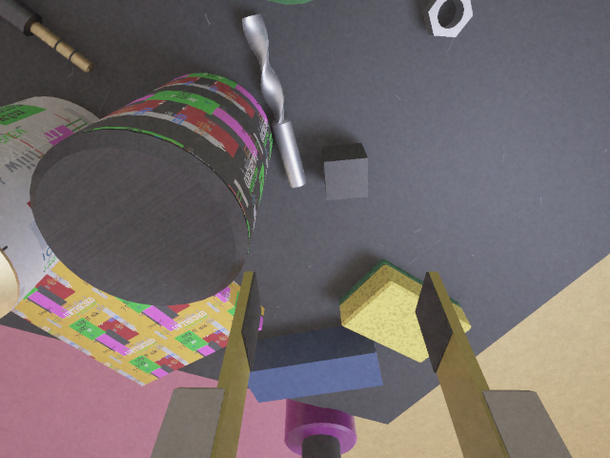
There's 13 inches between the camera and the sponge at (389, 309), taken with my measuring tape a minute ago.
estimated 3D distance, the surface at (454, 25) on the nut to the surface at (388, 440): 135 inches
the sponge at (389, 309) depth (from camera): 13 inches
